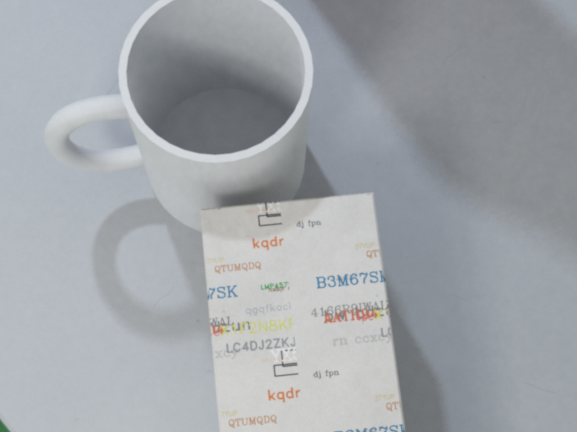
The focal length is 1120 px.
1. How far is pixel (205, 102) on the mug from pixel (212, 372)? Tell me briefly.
Straight line: 12.7 centimeters.
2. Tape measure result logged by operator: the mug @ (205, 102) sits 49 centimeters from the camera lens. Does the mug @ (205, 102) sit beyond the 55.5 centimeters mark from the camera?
Nope
